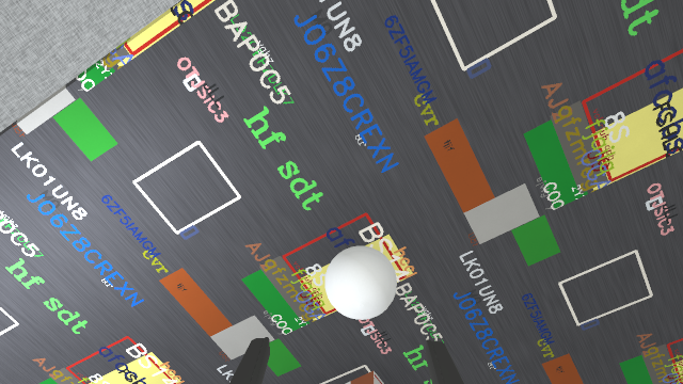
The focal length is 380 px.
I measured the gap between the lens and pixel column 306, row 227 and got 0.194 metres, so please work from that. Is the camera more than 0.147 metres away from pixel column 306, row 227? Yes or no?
Yes.
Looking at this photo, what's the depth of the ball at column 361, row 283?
0.168 metres.
